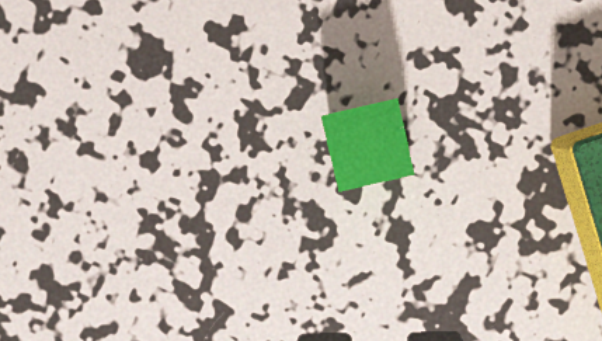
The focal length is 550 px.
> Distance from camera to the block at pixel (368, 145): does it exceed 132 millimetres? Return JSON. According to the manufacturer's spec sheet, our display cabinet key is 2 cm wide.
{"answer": true}
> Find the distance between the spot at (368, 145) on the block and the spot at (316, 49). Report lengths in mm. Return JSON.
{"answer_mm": 55}
